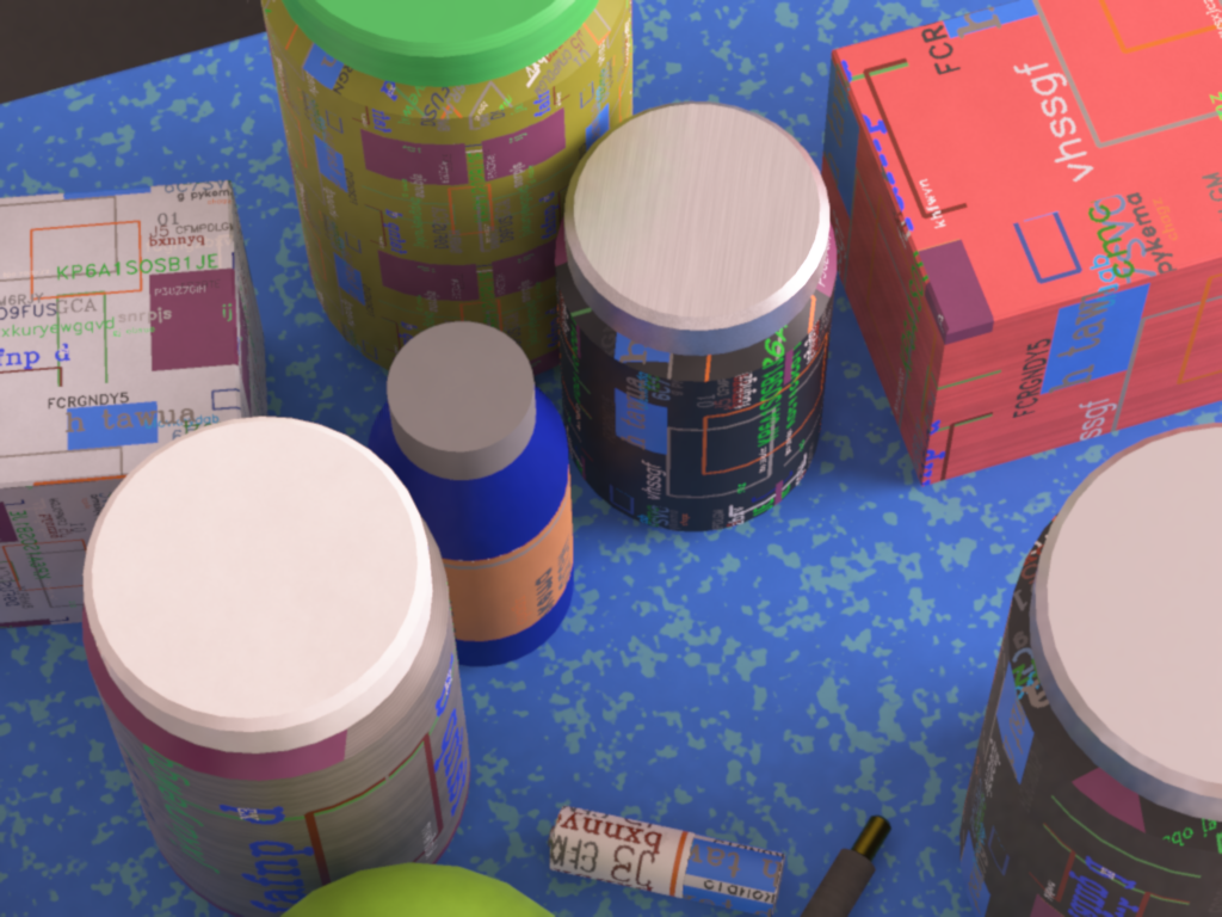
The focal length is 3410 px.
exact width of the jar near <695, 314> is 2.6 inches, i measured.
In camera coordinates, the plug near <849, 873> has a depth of 33.1 inches.
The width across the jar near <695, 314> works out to 2.6 inches.
